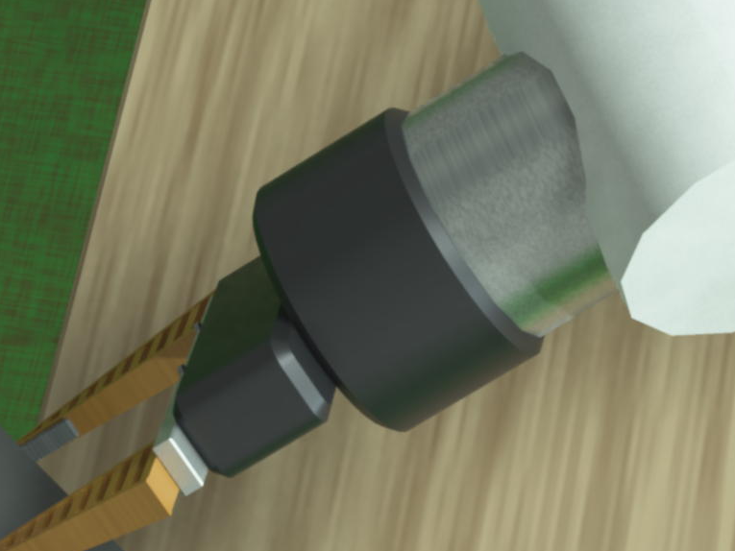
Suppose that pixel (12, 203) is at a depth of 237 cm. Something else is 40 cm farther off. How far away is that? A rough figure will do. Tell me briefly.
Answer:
That would be 277 cm.
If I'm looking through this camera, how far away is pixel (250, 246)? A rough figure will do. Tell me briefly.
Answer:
The camera is separated from pixel (250, 246) by 124 cm.
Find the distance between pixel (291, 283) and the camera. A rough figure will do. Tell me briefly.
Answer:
The depth at pixel (291, 283) is 95 cm.
